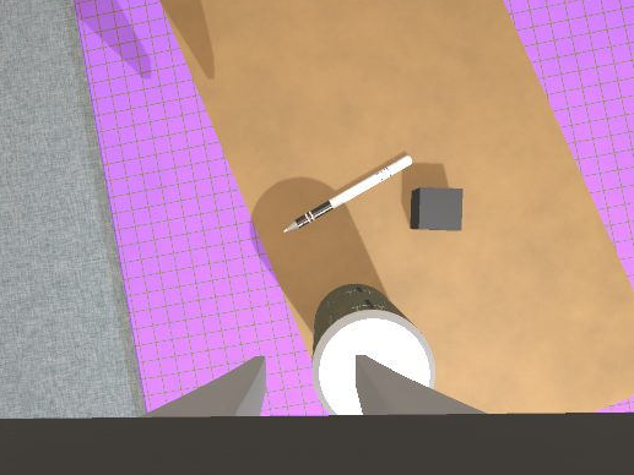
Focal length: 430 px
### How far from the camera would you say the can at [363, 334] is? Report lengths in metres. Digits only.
0.232

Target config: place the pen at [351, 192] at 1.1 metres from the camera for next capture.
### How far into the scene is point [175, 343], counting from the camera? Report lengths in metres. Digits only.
0.356

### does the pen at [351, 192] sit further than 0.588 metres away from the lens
no

